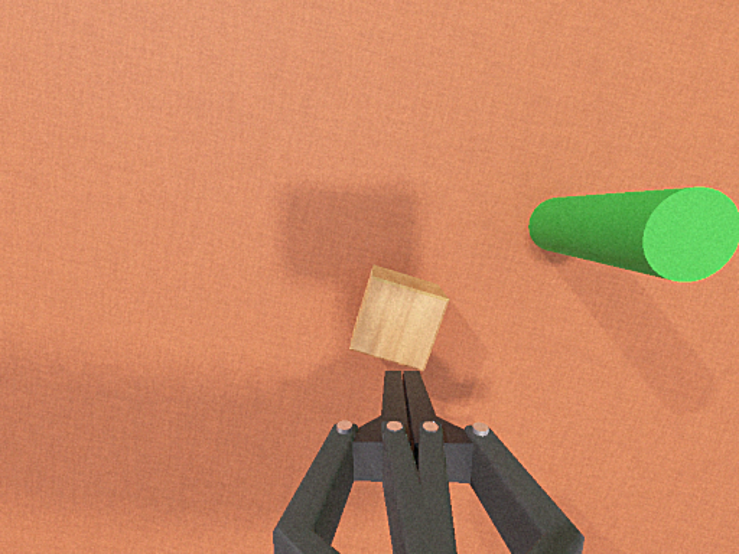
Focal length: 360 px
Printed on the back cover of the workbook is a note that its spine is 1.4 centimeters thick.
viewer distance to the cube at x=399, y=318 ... 15 centimeters
